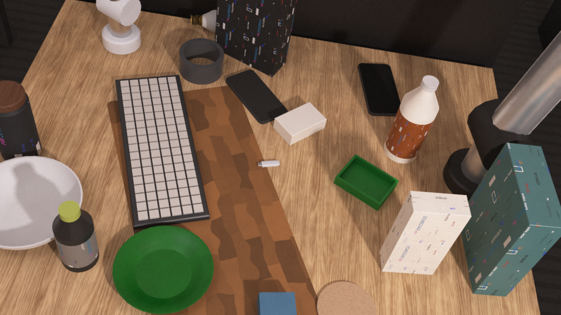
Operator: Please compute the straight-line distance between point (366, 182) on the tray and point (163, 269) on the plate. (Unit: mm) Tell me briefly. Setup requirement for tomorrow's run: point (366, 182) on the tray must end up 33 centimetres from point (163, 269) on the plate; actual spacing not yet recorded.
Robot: Around 419 millimeters, point to point.
